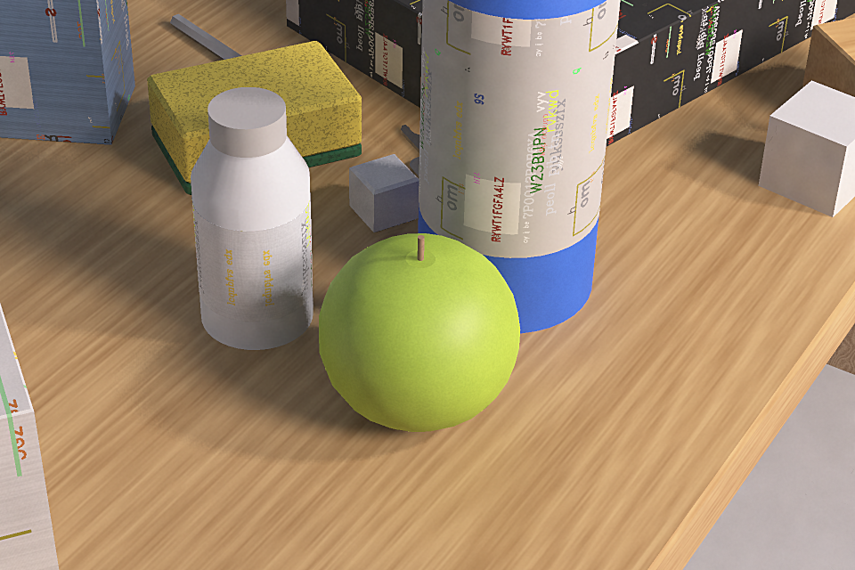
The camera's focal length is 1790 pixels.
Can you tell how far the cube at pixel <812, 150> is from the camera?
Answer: Its depth is about 80.7 cm.
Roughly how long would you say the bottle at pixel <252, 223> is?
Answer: Estimated 11 cm.
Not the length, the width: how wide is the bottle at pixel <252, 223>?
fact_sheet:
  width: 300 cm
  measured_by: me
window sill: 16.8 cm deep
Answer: 300 cm can't be right. It looks like about 4.6 cm.
